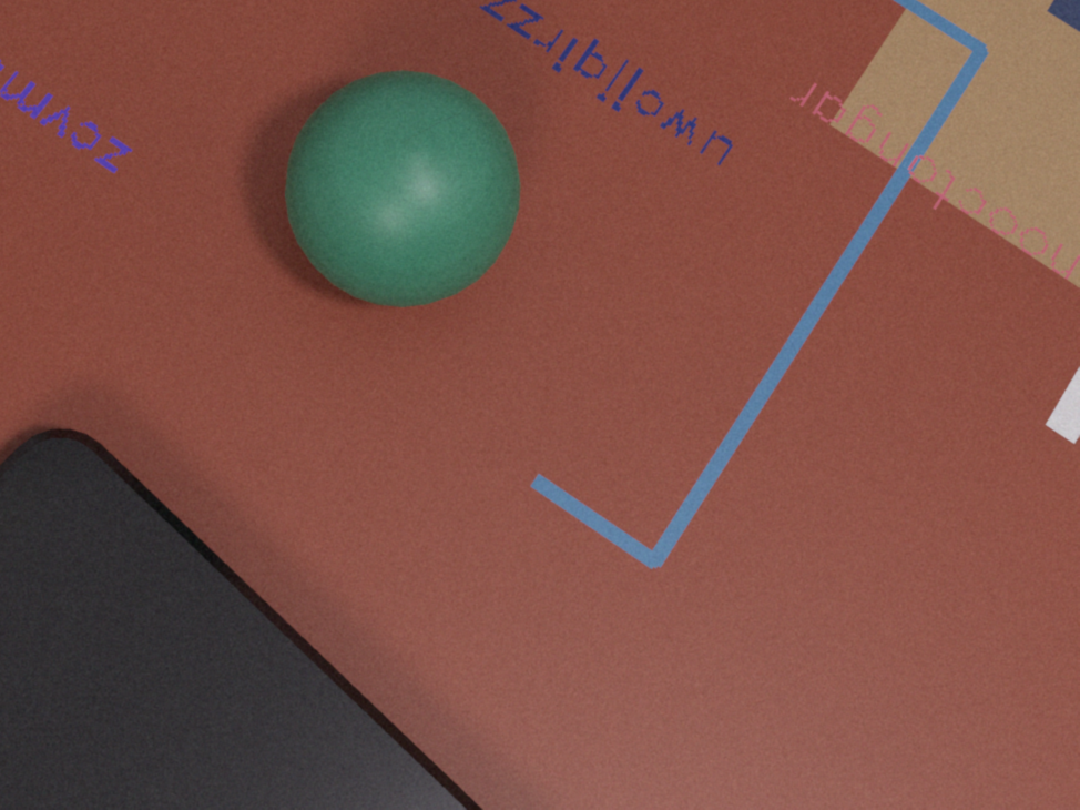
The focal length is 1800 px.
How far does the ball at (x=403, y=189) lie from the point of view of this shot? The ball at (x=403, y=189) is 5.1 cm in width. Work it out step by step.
True size = 5.1 cm (as stated)
Endpoints: (286, 177), (519, 200)
Size in pixels = sqrt((519 - 286)**2 + (200 - 177)**2) = 234 px
Depth = focal length * true size / size in pixels = 1800 * 5.1 / 234 = 39.2 cm
